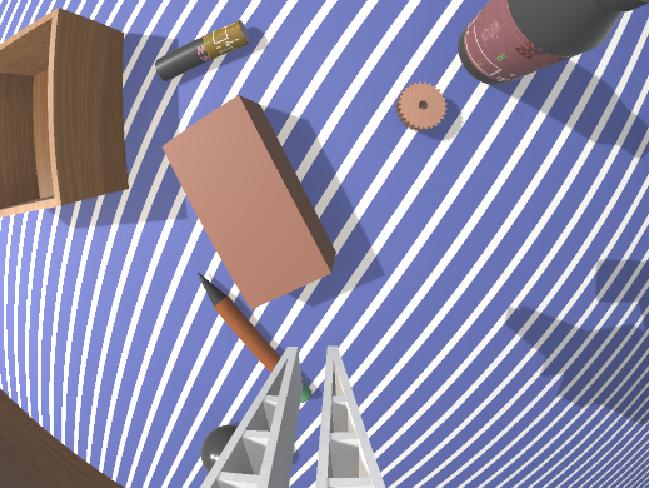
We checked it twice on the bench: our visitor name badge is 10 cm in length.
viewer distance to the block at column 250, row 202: 19.4 cm
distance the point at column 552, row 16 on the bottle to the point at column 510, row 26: 2.9 cm
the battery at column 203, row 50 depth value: 19.8 cm
